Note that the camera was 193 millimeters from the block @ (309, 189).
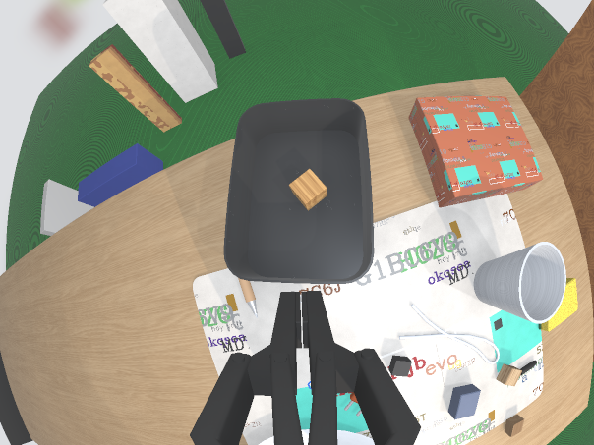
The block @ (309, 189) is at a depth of 193 millimeters.
